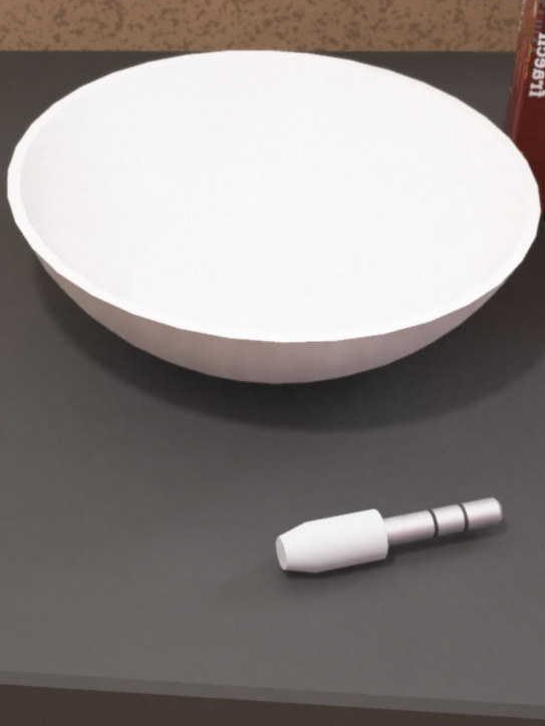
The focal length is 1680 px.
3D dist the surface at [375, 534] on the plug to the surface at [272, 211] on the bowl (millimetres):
139
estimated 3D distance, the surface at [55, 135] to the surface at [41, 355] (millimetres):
62
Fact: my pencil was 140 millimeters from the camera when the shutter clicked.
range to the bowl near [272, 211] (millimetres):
487
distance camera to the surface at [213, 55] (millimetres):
486
